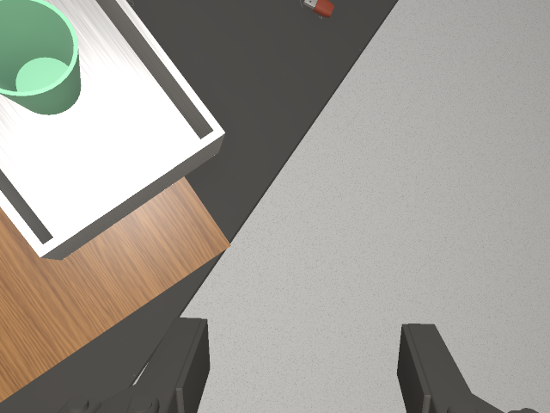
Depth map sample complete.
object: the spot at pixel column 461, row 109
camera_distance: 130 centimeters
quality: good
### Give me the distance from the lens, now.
130 centimeters

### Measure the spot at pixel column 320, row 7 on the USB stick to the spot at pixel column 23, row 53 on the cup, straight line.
22.8 centimeters

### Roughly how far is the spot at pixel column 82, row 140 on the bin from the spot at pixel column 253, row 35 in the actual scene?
15.7 centimeters

